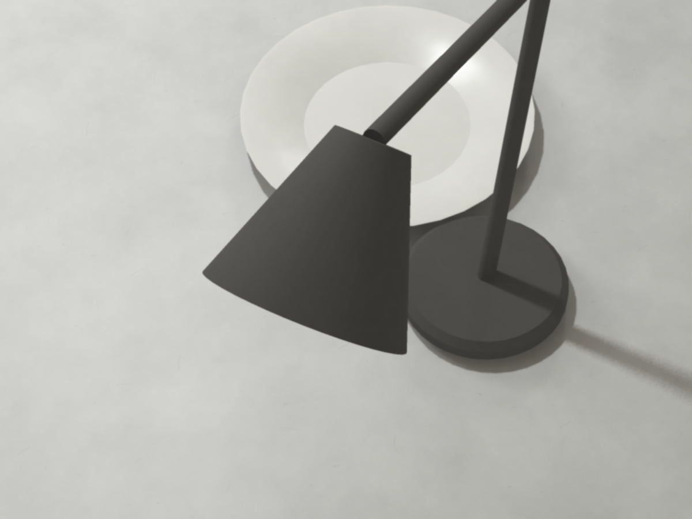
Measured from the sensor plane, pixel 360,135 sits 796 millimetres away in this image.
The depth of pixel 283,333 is 1093 millimetres.
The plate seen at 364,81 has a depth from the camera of 1207 millimetres.
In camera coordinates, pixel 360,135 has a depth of 796 millimetres.
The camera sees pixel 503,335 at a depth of 1069 millimetres.
